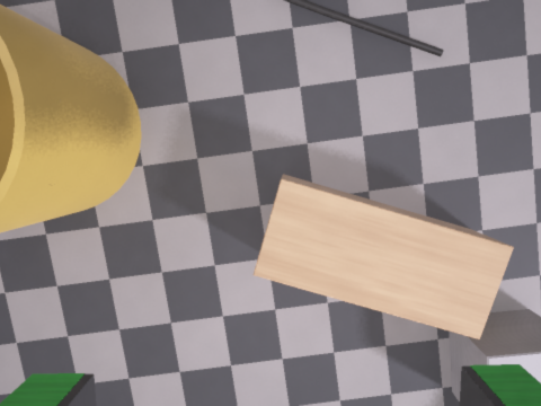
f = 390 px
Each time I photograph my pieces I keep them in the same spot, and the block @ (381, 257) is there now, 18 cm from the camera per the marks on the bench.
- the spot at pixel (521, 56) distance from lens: 20.7 cm
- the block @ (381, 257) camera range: 18 cm
